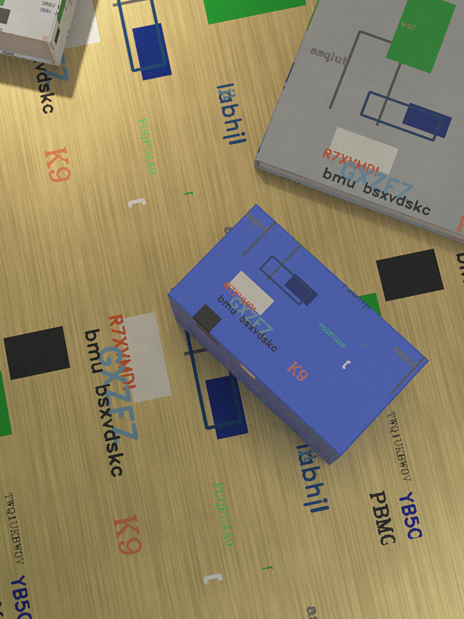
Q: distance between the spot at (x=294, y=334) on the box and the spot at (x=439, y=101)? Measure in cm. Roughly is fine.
19
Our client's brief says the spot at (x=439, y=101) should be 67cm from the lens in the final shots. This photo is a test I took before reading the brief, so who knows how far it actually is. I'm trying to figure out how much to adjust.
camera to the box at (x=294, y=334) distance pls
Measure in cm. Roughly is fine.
59
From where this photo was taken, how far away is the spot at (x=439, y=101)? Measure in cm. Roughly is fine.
68
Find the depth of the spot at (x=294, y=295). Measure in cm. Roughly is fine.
60
